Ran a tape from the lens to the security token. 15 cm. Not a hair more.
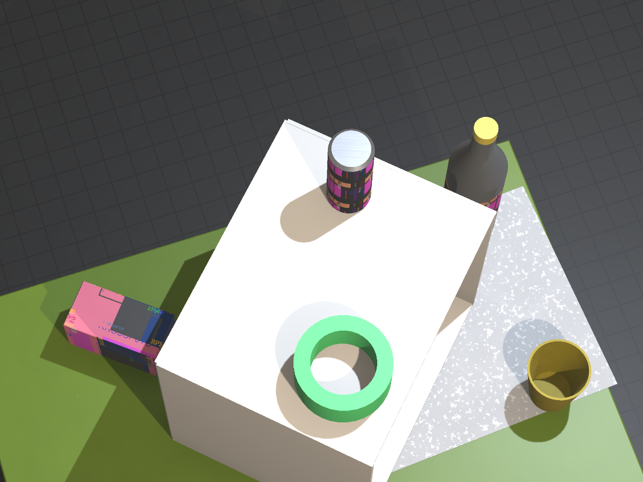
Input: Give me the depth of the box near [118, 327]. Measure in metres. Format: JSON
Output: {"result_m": 2.54}
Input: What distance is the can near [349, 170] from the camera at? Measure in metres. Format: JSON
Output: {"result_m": 2.22}
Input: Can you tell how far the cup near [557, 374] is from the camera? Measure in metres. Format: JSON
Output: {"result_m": 2.6}
